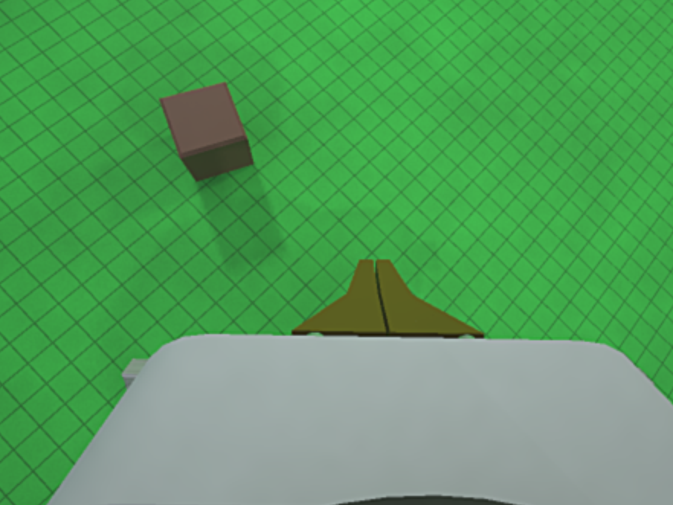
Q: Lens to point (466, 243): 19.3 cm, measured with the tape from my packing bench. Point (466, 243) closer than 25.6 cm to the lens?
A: Yes.
